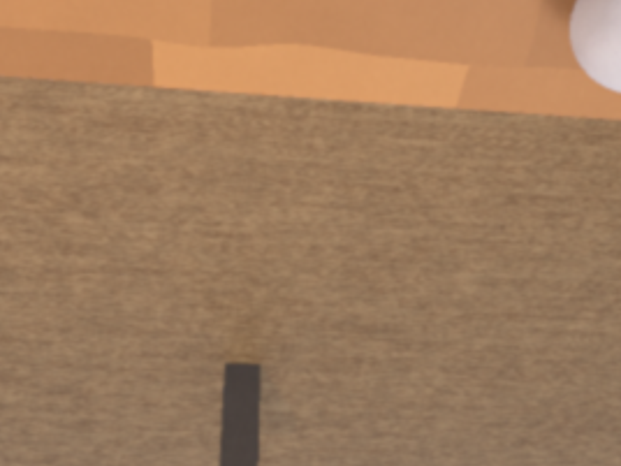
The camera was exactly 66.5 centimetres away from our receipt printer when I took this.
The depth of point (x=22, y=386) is 243.8 centimetres.
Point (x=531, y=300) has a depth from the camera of 218.3 centimetres.
